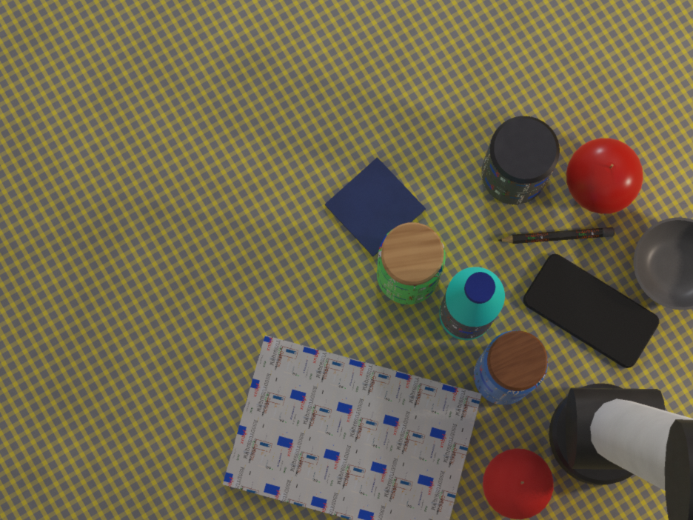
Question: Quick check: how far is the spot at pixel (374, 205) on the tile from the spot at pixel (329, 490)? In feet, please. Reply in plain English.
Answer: Roughly 1.1 feet in a straight line.

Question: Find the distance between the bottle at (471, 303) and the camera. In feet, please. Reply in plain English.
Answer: 4.9 feet from the camera.

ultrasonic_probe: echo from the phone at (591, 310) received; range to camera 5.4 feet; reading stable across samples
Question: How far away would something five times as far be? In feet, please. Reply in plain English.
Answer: It works out to 27 feet.

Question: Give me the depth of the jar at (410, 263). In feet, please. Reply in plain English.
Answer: 5 feet.

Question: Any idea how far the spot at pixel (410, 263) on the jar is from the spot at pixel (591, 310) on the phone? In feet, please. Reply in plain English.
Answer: Straight line: 0.8 feet.

